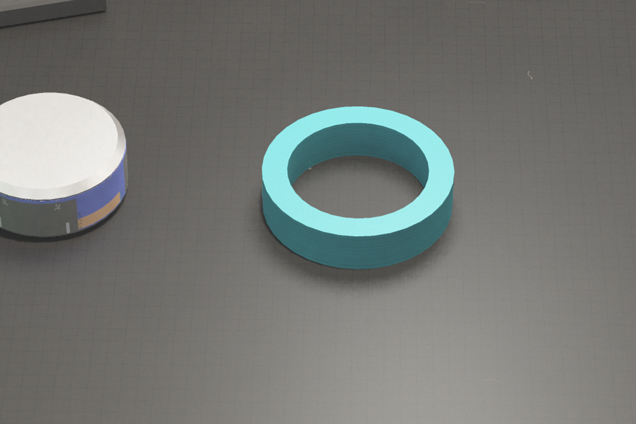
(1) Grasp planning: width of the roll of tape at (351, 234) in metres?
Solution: around 0.1 metres
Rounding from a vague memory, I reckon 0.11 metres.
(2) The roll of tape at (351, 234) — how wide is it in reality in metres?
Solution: around 0.1 metres
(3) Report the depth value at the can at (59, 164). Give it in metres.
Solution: around 1.43 metres
